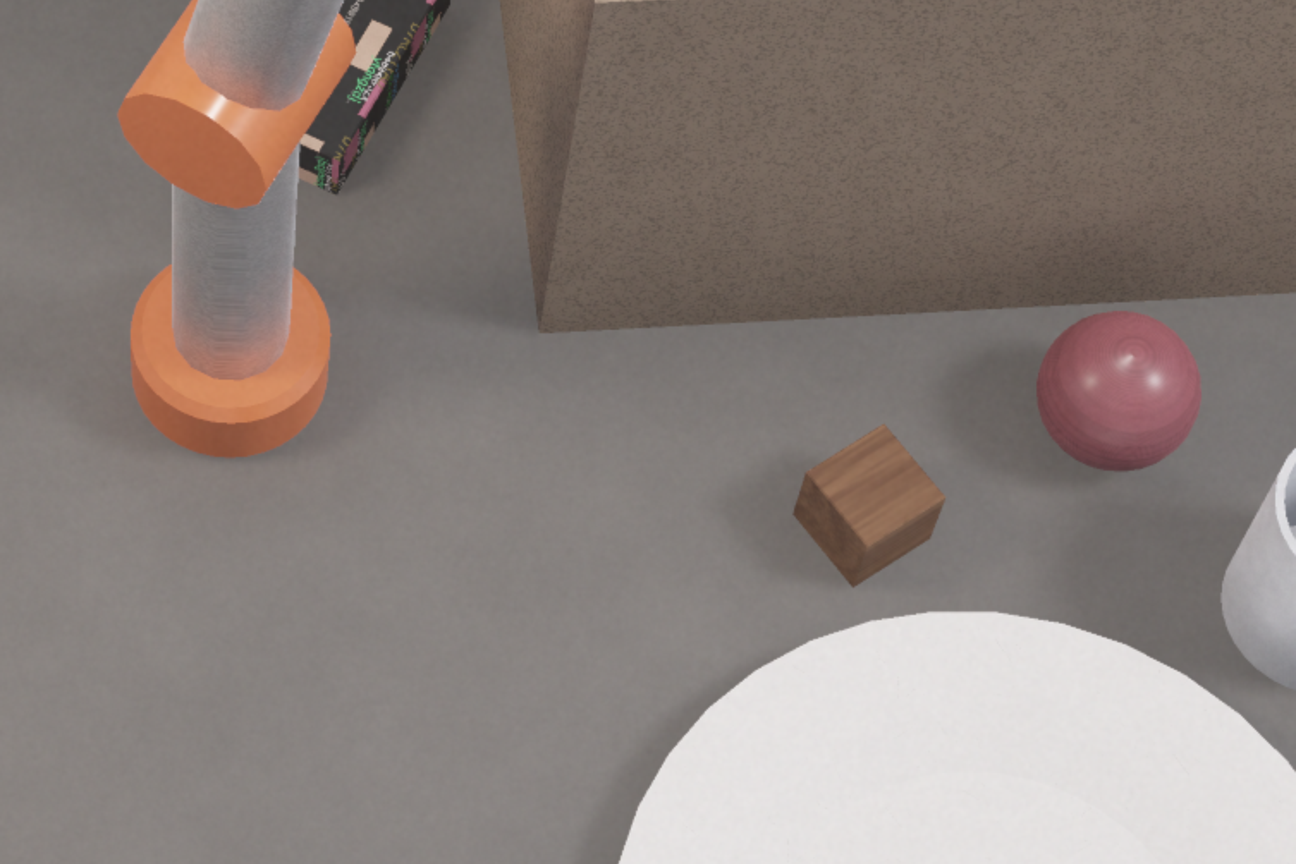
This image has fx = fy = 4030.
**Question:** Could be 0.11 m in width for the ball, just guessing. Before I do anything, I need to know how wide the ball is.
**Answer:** It measures about 0.06 m.

